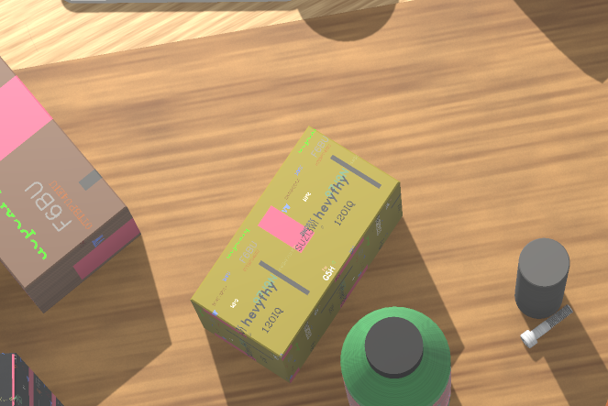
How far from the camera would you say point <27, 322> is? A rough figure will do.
1.4 m
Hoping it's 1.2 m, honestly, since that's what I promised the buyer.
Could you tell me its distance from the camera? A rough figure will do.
1.4 m
